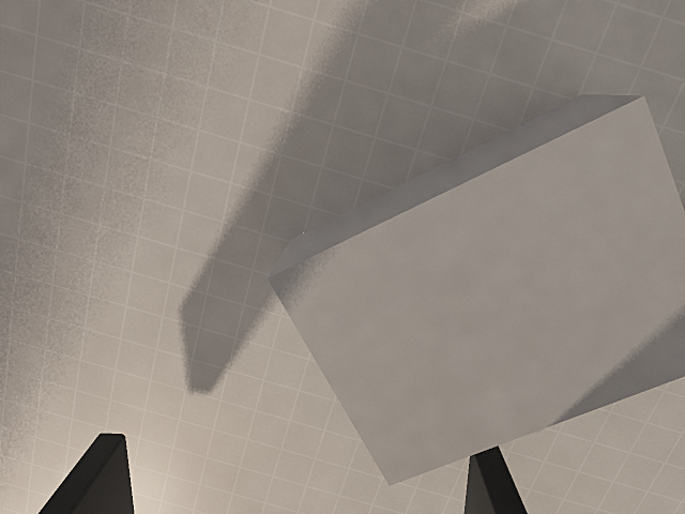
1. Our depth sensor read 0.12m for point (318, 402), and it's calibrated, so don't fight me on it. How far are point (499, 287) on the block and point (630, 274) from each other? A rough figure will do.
I get 0.02m.
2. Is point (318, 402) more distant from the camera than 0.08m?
Yes.
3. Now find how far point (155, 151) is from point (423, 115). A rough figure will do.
0.05m
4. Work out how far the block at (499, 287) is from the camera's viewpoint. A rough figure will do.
0.08m.
